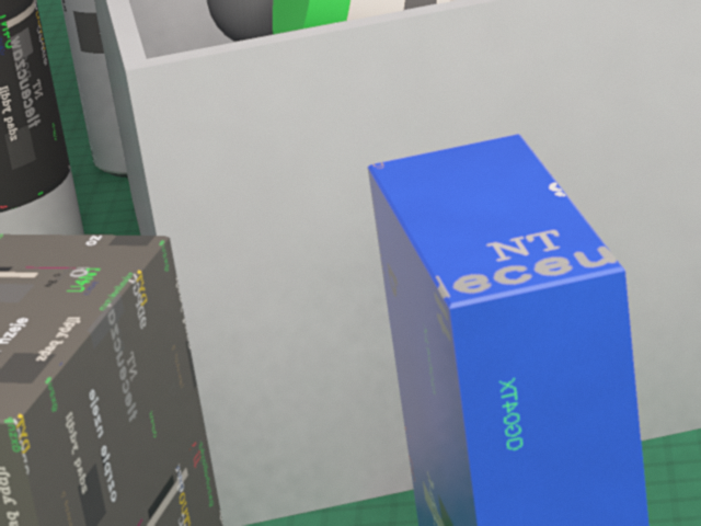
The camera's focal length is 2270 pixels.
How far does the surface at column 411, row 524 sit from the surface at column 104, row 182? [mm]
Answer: 358
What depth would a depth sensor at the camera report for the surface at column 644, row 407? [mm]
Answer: 790
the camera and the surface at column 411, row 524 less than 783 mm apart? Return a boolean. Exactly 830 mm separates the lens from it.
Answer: false
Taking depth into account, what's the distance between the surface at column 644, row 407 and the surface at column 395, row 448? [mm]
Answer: 96
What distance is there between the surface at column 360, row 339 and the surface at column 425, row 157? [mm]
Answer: 177
